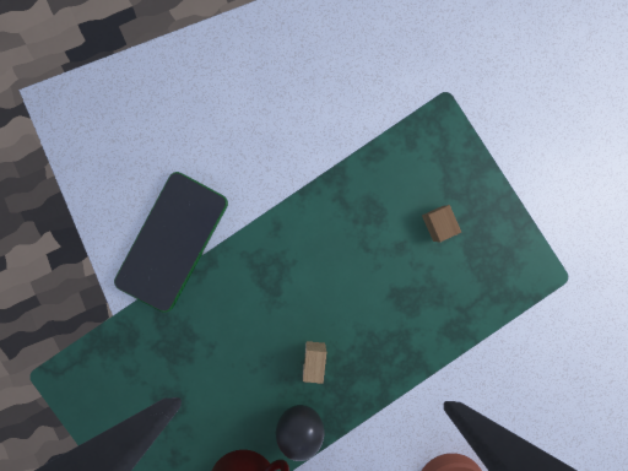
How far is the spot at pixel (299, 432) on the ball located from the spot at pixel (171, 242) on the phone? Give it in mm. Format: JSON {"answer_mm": 262}
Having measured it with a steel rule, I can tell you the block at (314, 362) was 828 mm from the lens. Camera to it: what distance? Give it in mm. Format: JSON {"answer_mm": 828}
